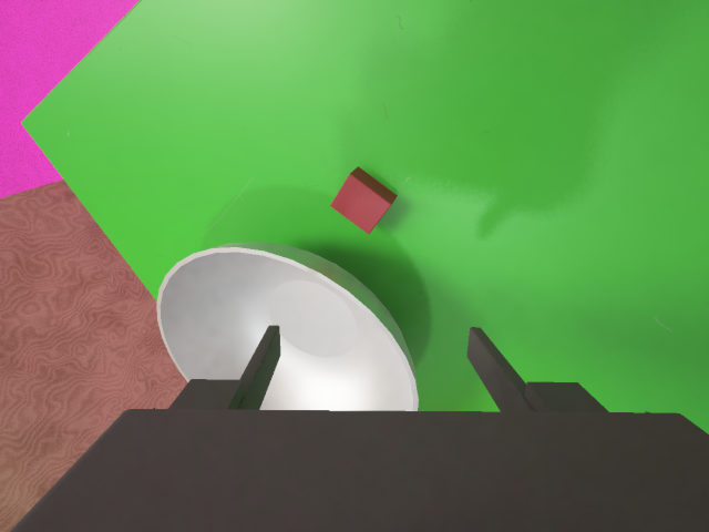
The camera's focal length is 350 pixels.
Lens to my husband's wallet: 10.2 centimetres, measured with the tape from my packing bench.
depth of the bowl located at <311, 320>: 28.1 centimetres
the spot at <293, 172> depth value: 22.3 centimetres
